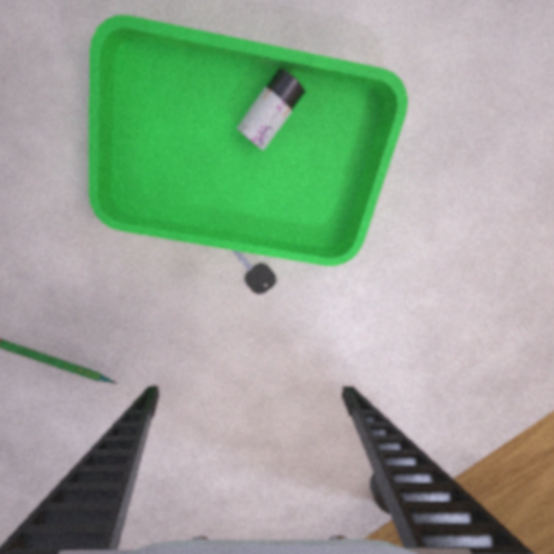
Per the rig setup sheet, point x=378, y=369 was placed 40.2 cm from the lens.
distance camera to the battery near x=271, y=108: 27.4 cm
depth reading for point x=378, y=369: 40.2 cm
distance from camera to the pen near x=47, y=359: 34.7 cm
